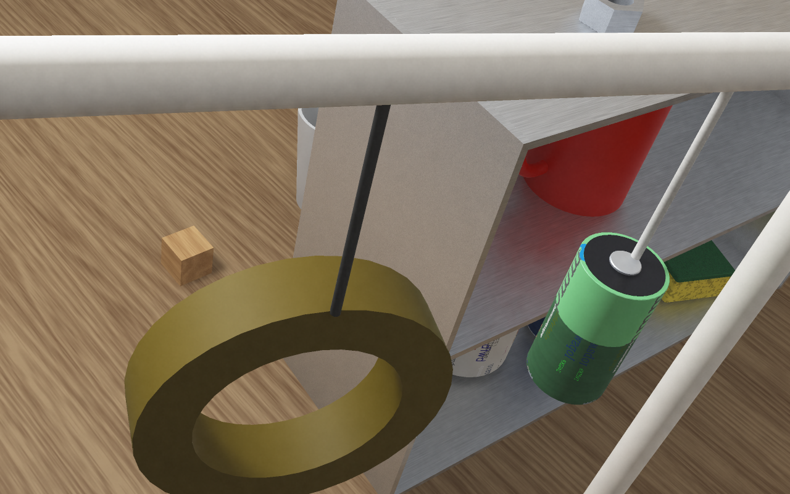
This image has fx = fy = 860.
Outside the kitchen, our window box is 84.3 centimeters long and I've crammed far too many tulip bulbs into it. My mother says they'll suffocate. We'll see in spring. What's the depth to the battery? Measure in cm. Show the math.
Real size ~ 3.2 cm
Endpoints: (556, 295), (633, 342)
Apparent size = sqrt((633 - 556)**2 + (342 - 295)**2) = 90 px
Distance from the camera = focal length * real size / apparent size = 860 * 3.2 / 90 = 30.6 cm
